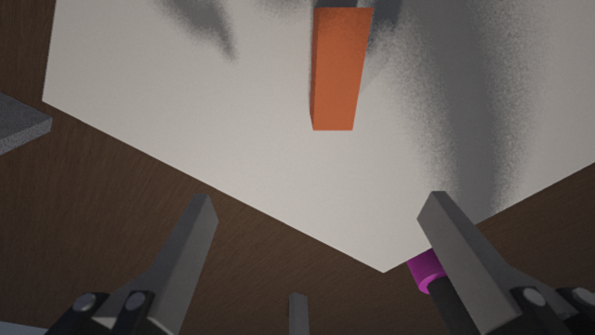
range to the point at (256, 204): 11.5 inches
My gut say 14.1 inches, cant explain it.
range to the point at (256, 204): 11.5 inches
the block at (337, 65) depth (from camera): 6.1 inches
